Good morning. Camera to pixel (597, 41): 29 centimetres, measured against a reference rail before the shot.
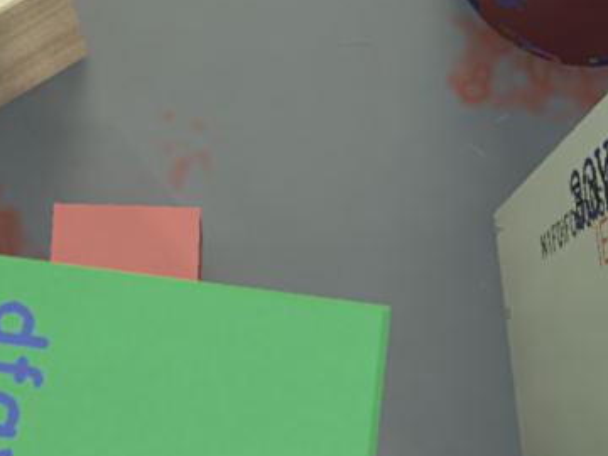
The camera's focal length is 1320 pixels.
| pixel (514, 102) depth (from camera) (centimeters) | 31 |
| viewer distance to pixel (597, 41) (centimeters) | 29 |
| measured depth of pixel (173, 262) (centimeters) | 26.8 |
